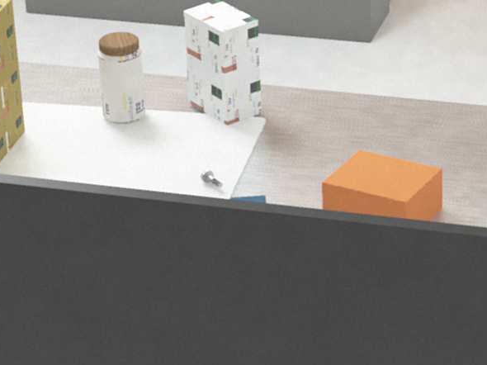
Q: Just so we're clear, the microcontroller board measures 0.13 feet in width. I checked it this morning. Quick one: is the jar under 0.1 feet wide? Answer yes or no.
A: No
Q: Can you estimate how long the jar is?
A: Approx. 0.4 feet
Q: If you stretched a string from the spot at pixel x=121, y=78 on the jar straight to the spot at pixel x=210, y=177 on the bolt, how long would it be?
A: Approx. 0.8 feet
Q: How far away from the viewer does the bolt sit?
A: Approx. 10.3 feet
